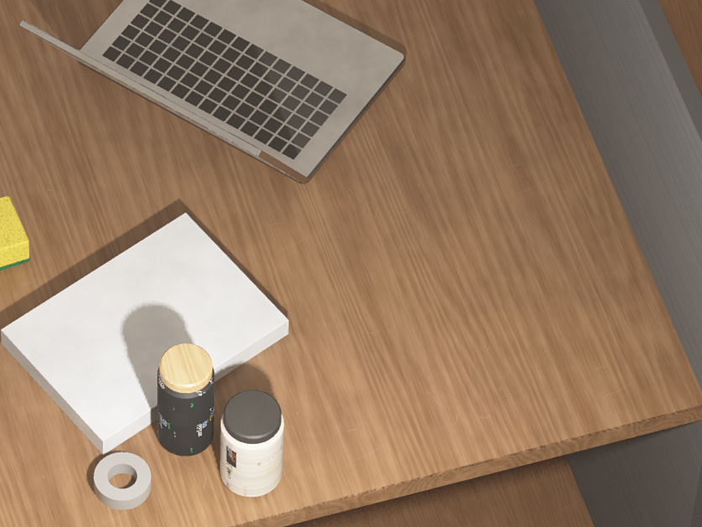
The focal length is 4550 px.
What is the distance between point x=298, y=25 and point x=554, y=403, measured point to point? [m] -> 0.58
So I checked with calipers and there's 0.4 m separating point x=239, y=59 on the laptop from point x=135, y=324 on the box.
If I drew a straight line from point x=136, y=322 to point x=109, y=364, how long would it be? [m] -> 0.06
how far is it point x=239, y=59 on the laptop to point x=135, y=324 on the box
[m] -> 0.4
